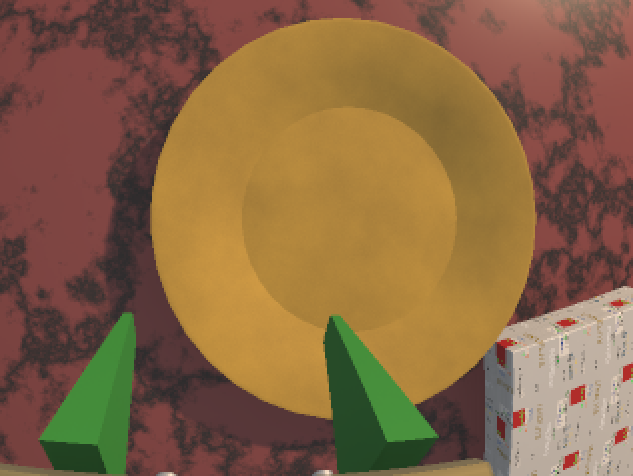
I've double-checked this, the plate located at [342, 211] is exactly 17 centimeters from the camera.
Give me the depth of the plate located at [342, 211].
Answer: In camera coordinates, the plate located at [342, 211] has a depth of 17 centimeters.
